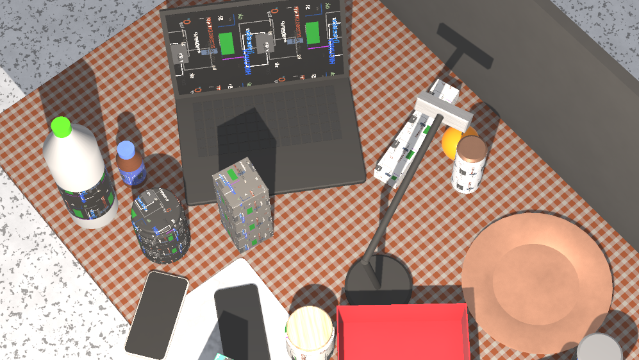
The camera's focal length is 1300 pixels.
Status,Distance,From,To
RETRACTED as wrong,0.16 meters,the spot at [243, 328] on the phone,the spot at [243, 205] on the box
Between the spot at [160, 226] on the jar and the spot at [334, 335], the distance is 0.34 meters.
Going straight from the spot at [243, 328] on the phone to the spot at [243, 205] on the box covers 0.23 meters.
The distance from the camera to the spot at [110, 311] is 3.07 meters.
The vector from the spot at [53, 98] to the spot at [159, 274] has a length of 0.42 meters.
